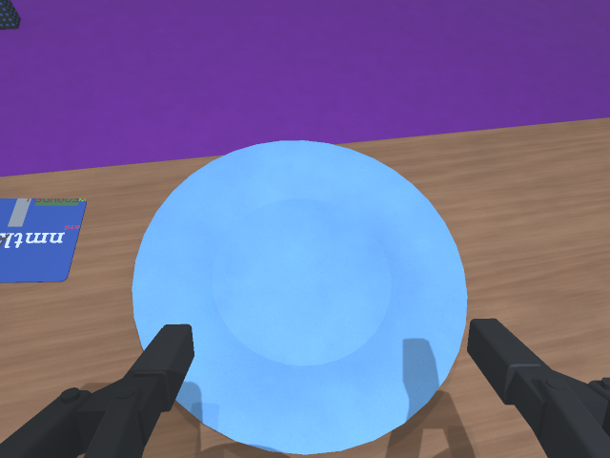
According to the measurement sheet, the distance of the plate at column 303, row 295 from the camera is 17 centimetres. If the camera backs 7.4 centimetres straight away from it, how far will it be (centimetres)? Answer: 24.4
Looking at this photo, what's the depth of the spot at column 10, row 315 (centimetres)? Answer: 15.9
